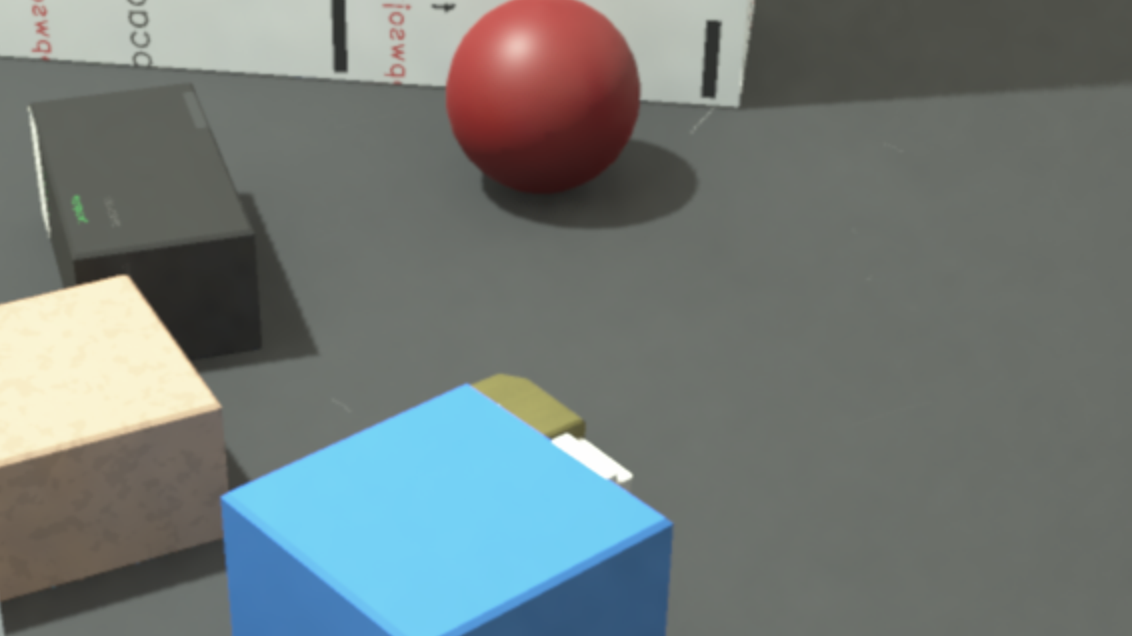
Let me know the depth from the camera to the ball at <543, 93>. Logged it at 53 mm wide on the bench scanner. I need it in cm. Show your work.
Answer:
Real span: about 5.3 cm (given)
Edges: (474, 163), (612, 25)
Span in the image = sqrt((612 - 474)^2 + (163 - 25)^2) = 195 px
Focal length: about 2280 px
Distance from the camera = focal length * real span / span in the image = 2280 * 5.3 / 195 = 62.0 cm
